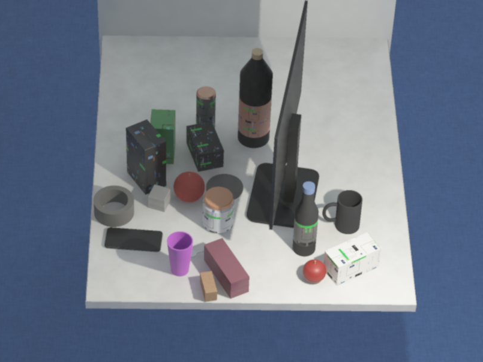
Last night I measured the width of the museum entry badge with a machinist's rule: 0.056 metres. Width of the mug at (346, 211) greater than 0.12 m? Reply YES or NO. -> NO
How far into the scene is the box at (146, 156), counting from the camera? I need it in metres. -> Its depth is about 4.54 m.
